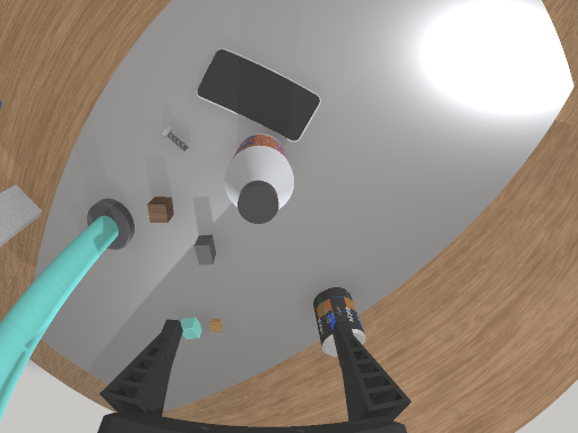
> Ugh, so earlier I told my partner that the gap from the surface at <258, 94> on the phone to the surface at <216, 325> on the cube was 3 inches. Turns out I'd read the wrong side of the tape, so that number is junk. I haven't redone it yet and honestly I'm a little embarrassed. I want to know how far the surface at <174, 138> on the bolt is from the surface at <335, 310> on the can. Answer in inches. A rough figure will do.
About 14 inches
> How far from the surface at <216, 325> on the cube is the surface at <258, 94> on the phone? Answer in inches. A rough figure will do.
About 16 inches
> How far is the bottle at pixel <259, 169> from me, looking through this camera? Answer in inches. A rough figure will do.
About 8 inches
